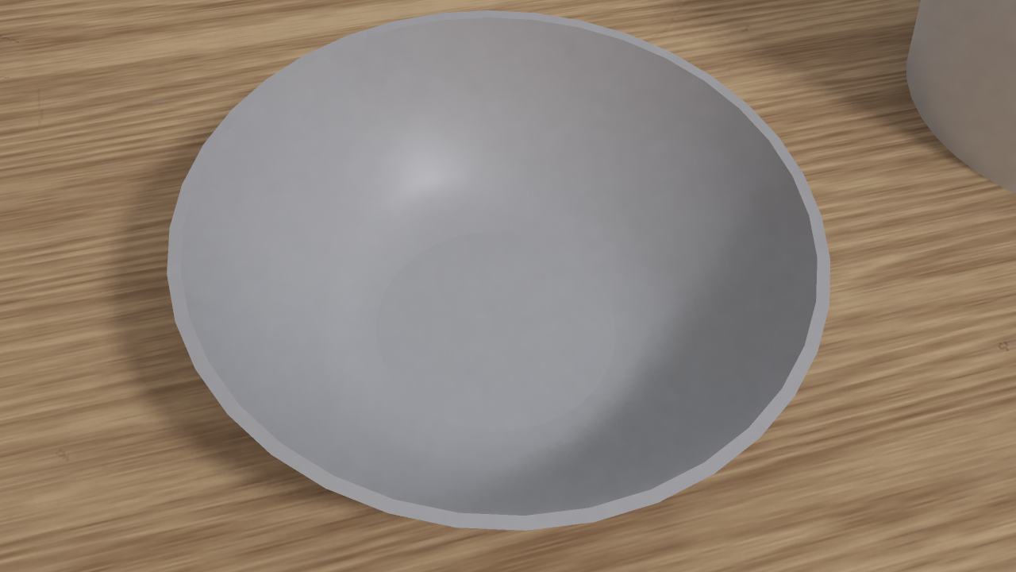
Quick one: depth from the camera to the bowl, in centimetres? 28.4
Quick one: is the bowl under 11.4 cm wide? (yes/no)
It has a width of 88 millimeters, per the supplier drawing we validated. yes
